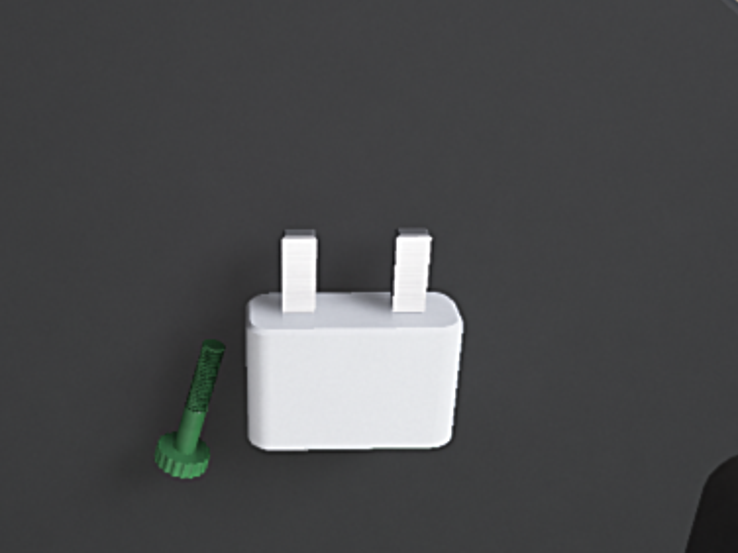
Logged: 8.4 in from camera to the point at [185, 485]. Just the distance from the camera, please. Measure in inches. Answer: 8.4 in from the camera.
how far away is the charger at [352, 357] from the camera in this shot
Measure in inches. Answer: That's 7.2 in.
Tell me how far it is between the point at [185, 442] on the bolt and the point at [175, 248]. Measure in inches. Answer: I get 1.7 in.
